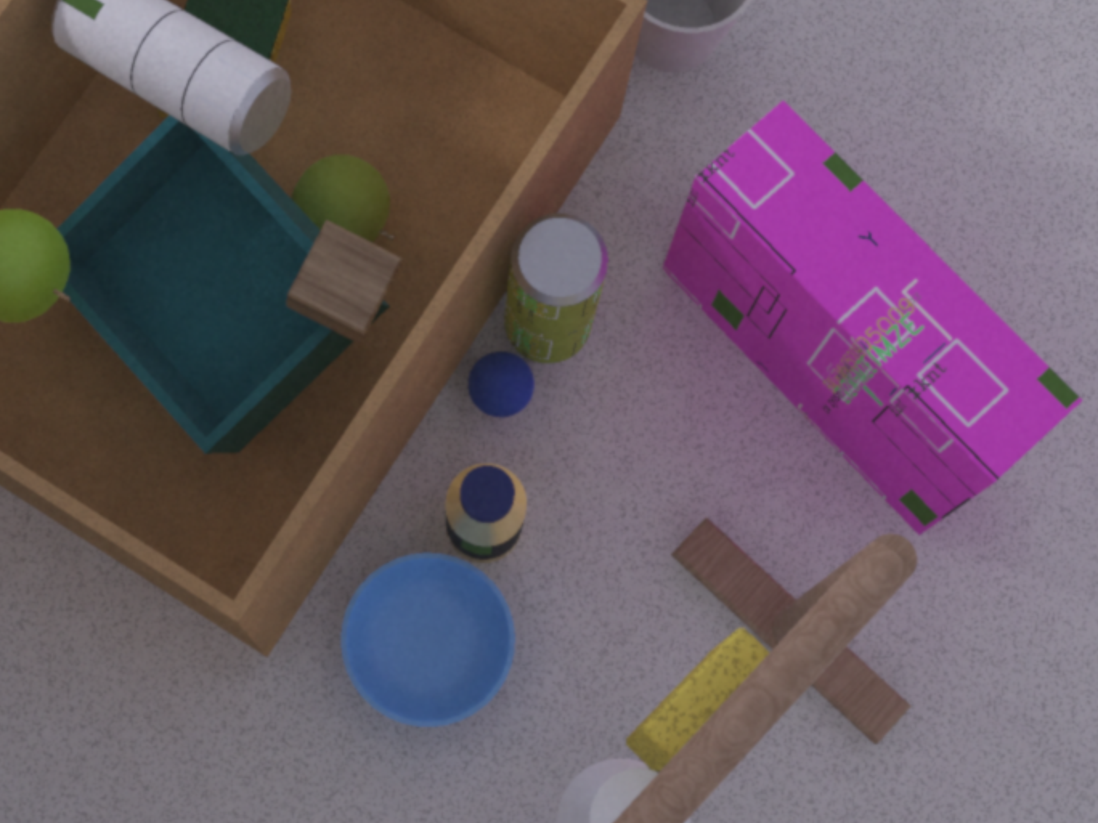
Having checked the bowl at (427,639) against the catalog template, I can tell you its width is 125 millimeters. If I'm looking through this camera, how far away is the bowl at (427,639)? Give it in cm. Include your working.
Real size ≈ 12.5 cm (from the question)
Edges: (341, 640), (514, 640)
Size in the image = 514 - 341 = 173 px
Focal length ≈ 1980 px
Depth = focal length * real size / size in the image = 1980 * 12.5 / 173 = 143.1 cm
